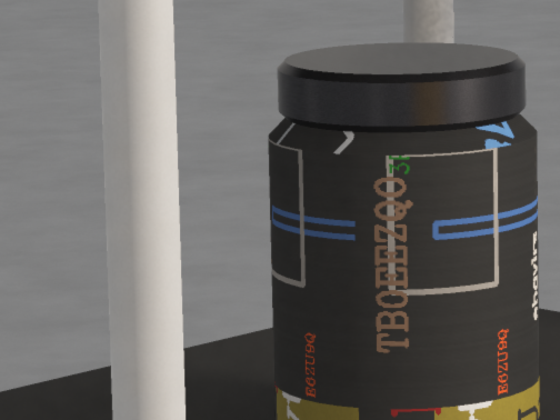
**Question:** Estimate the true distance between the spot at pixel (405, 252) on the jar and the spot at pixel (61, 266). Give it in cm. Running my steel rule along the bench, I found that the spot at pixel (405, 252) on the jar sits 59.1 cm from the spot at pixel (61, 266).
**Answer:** 59.1 cm

